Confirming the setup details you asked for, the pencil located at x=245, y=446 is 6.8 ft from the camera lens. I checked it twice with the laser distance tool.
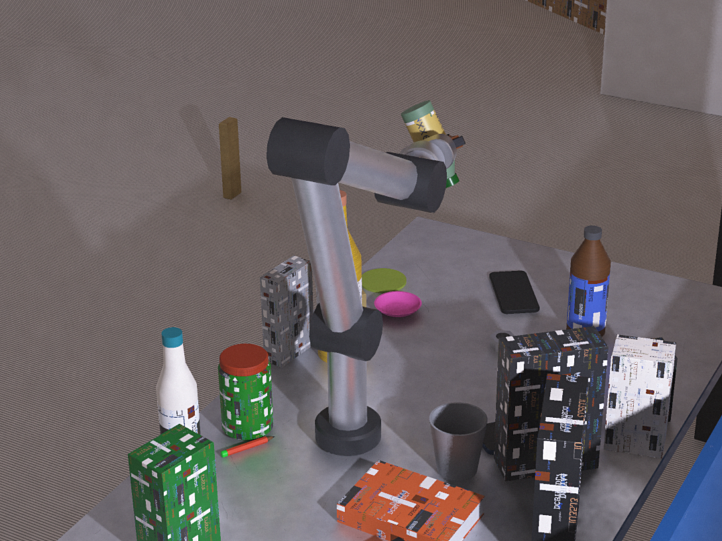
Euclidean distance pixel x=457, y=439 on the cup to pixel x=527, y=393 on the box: 0.4 ft
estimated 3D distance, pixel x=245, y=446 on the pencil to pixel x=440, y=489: 1 ft
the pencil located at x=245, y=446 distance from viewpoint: 6.8 ft
